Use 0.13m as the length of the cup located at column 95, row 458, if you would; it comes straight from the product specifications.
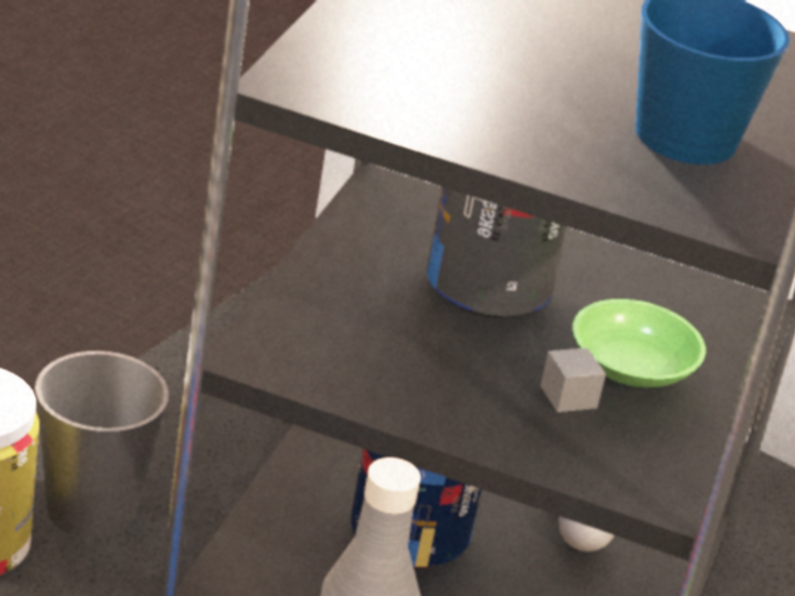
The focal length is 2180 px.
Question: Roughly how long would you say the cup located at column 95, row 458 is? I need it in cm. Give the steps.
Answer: True span: about 13.0 cm (given)
There's nothing to calculate: the length is 13.0 cm.
